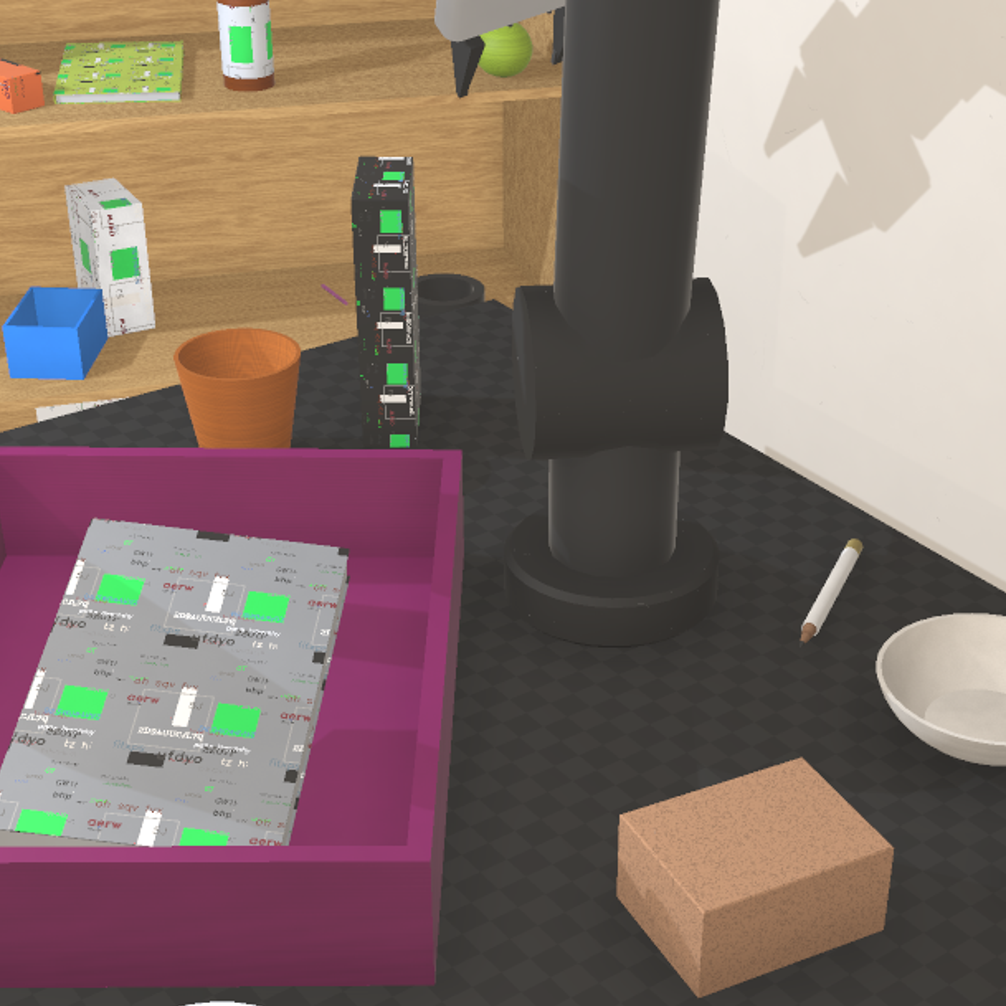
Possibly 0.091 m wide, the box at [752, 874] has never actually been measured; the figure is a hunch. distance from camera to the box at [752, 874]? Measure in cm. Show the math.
Physical size ≈ 12.4 cm
Endpoints: (633, 916), (873, 827)
Size in pixels = √((873 − 633)² + (916 − 827)²) = 256 px
Focal length ≈ 1920 px
Depth = focal length × physical size / size in pixels = 1920 × 12.4 / 256 = 93.0 cm
